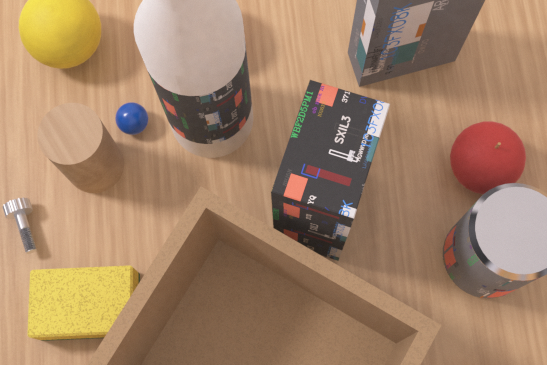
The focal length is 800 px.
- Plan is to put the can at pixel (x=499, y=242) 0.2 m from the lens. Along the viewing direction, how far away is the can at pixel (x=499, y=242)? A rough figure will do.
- Approx. 0.59 m
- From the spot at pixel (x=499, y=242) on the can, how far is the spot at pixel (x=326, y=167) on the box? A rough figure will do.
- Approx. 0.15 m
